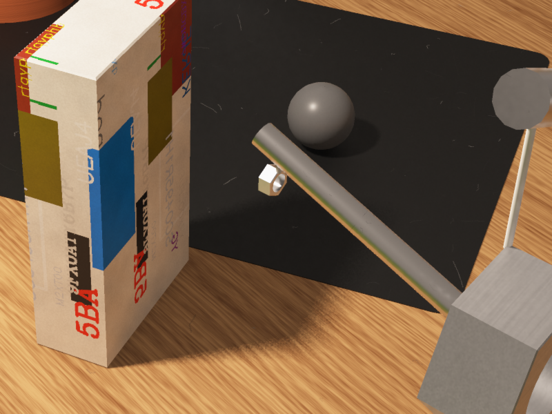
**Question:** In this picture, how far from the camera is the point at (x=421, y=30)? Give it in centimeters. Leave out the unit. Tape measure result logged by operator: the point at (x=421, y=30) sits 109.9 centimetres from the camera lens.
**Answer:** 109.9

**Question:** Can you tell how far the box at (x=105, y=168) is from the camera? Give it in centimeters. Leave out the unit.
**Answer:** 69

